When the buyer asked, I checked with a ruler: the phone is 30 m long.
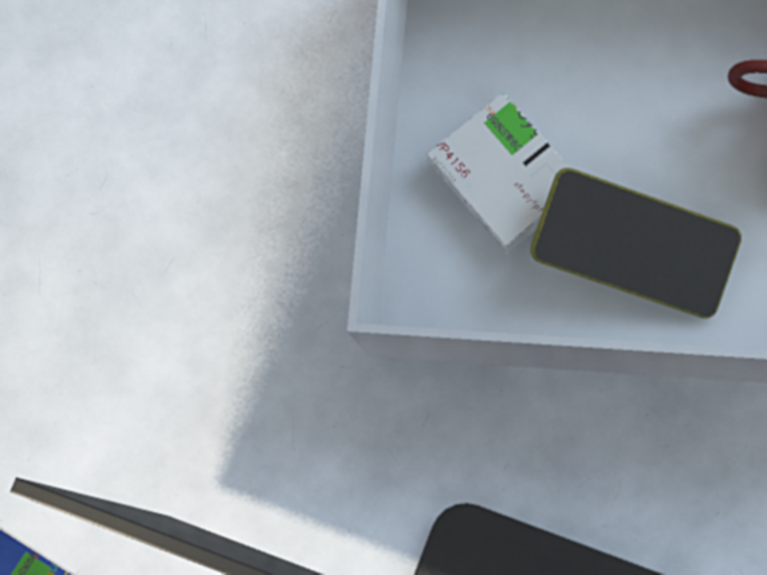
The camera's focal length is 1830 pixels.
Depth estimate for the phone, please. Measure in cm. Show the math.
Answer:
30 m can't be right, so I'll go by the picture.
Real span ≈ 14.7 cm
Opposite edges: (543, 211), (729, 274)
Apparent span = sqrt((729 - 543)^2 + (274 - 211)^2) = 196 px
Depth = focal length * real span / apparent span = 1830 * 14.7 / 196 = 137.2 cm
